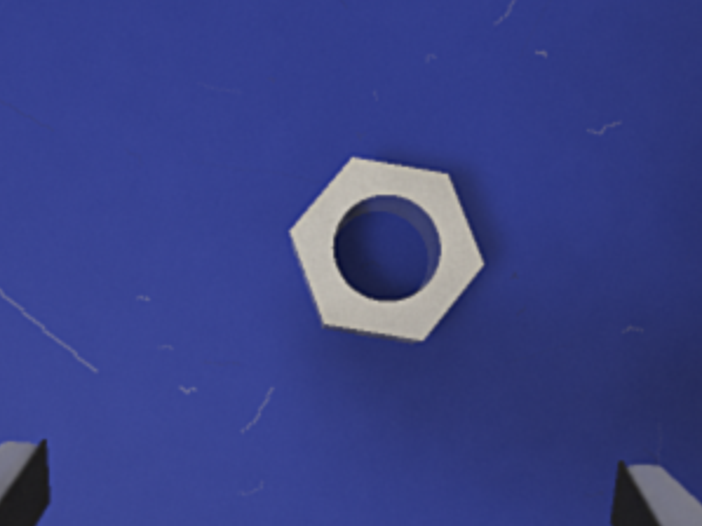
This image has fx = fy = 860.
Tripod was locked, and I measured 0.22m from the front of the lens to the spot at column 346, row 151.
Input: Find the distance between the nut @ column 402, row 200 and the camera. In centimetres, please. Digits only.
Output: 20.2
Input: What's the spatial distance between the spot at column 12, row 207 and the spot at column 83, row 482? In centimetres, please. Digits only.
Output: 7
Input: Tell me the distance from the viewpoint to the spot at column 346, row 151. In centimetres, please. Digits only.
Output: 22
